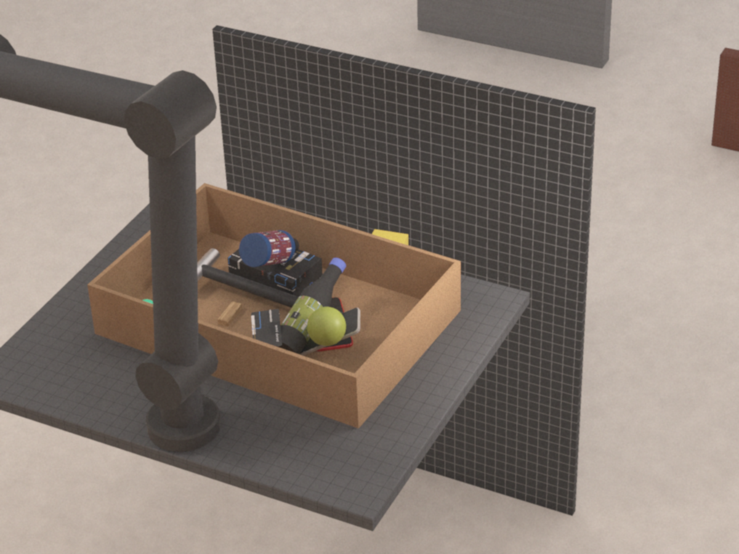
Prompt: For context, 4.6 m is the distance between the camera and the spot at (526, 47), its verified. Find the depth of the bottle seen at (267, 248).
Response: 2.62 m

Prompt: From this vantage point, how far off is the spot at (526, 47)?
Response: 4.6 m

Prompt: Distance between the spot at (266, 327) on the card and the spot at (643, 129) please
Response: 1.95 m

